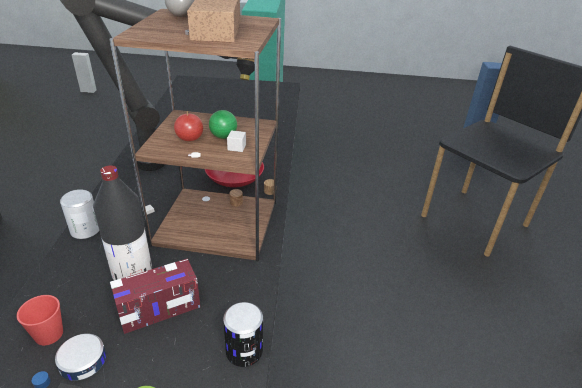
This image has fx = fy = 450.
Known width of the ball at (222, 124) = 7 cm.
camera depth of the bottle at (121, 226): 99 cm
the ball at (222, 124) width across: 7 cm
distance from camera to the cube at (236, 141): 112 cm
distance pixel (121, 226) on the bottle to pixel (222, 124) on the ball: 35 cm
